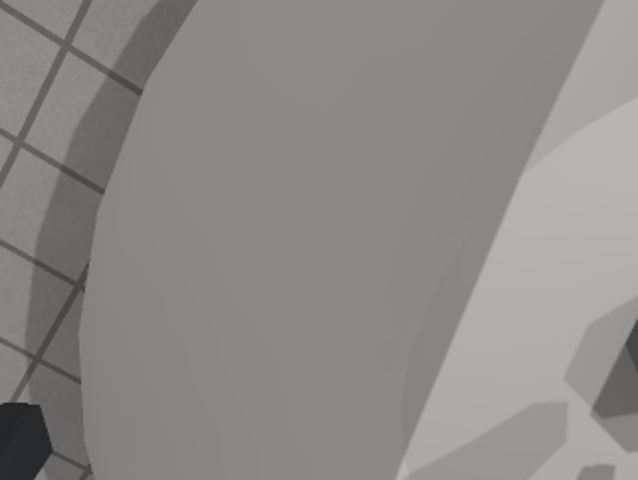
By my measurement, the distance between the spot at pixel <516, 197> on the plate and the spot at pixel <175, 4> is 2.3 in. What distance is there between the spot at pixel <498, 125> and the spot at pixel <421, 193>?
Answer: It comes to 0.6 in.
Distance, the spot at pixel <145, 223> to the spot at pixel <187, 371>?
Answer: I get 1.1 in.
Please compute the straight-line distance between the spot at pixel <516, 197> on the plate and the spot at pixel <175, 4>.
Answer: That's given as 2.3 in.
